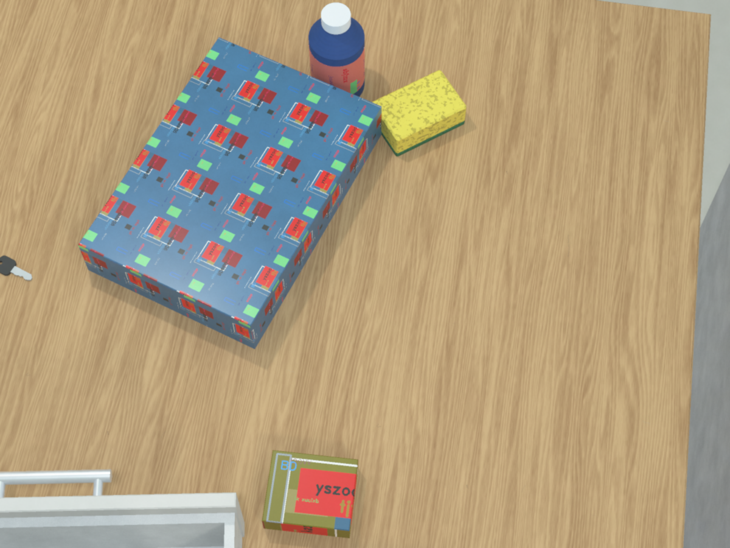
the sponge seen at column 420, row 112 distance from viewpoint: 1.43 meters.
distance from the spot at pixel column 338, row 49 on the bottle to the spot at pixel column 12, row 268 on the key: 0.4 meters.
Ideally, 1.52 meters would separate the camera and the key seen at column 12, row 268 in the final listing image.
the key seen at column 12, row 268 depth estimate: 1.39 meters.
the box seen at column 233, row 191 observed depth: 1.36 meters.
